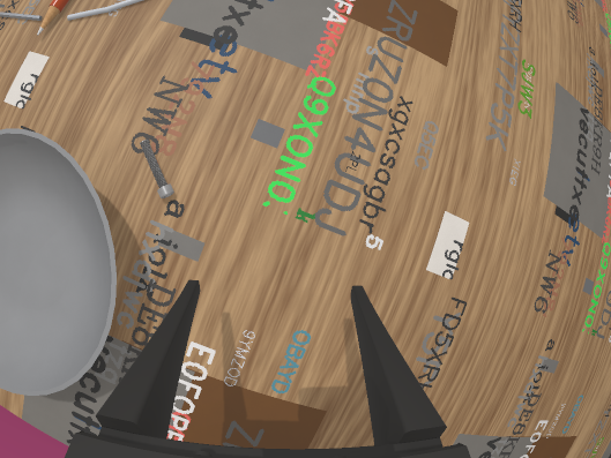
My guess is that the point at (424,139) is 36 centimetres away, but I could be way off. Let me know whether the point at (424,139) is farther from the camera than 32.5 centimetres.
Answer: No.
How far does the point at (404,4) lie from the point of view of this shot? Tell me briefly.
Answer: That's 23.2 centimetres.
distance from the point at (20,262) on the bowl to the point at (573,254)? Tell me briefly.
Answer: Around 45.4 centimetres, point to point.
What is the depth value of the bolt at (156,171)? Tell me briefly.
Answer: That's 19.4 centimetres.
